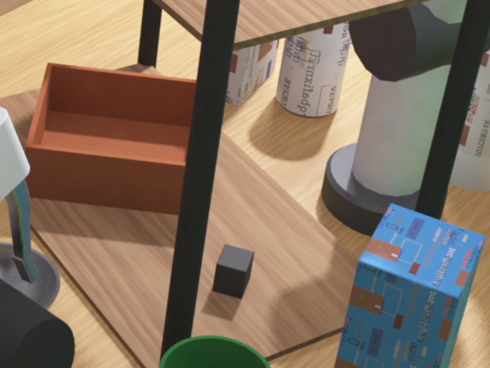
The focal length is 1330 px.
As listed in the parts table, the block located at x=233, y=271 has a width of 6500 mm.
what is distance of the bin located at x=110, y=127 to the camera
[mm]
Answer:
1306 mm, roughly.
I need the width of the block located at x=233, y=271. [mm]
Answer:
Roughly 29 mm. The 6500 mm figure must have the wrong number or unit.
